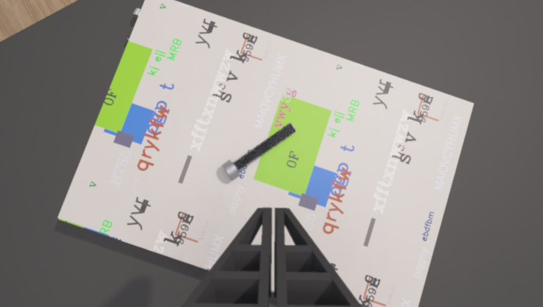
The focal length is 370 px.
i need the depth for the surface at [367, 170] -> ~250 mm
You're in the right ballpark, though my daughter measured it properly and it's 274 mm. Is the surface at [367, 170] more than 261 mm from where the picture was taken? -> yes
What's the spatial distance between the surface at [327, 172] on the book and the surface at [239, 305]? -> ~190 mm
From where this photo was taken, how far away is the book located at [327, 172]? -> ~272 mm
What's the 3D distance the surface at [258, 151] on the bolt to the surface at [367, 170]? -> ~82 mm
